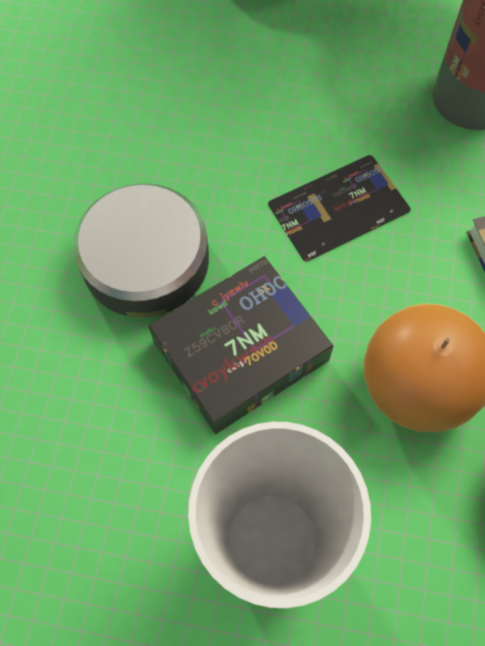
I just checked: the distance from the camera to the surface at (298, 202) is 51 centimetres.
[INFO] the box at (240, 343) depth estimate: 43.9 centimetres.
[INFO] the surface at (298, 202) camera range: 51 centimetres.
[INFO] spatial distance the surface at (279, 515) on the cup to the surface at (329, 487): 7.3 centimetres.
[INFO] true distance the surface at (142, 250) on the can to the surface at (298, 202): 12.1 centimetres.
